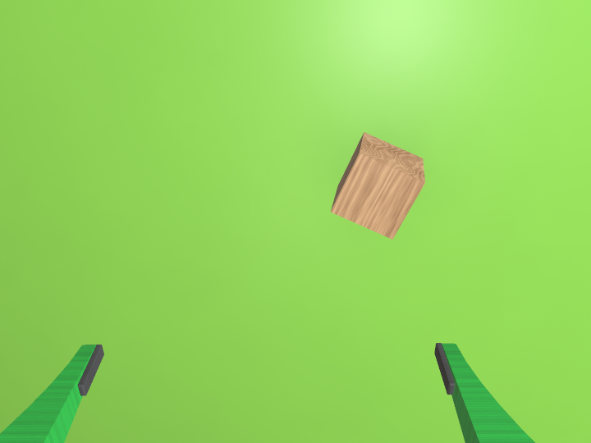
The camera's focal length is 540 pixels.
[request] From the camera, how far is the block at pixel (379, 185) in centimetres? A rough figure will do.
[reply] 27
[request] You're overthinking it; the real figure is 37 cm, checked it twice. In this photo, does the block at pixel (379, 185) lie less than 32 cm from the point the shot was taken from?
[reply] No.
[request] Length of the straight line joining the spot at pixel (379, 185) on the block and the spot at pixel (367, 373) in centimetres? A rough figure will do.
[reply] 22
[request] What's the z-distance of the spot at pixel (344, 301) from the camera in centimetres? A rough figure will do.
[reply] 48
